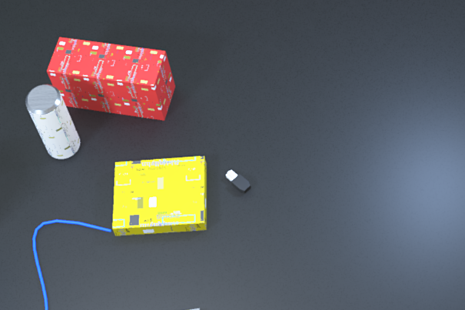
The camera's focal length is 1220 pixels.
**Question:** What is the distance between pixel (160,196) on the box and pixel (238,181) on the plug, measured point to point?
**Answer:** around 0.12 m

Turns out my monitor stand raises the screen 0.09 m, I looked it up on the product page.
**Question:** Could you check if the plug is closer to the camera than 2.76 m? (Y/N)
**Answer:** Y

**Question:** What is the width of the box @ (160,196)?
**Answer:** around 0.14 m

